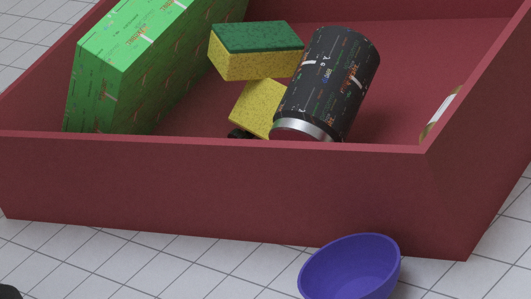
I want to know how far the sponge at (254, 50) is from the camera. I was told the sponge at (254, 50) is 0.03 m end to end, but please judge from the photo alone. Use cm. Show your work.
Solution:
Physical size ≈ 10.3 cm
Edges: (207, 53), (304, 48)
Size in the image = √((304 - 207)² + (53 - 48)²) = 97 px
Focal length ≈ 1440 px
Depth = focal length × physical size / size in the image = 1440 × 10.3 / 97 = 152.9 cm
